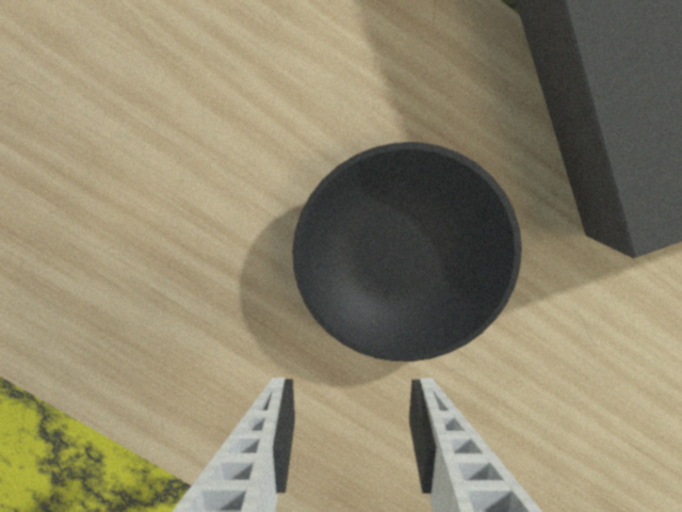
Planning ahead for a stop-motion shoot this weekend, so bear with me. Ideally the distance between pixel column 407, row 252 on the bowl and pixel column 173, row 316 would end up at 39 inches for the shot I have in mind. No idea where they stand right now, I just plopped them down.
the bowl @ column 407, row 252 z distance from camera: 8.7 inches
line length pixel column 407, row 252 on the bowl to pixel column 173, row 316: 5.1 inches
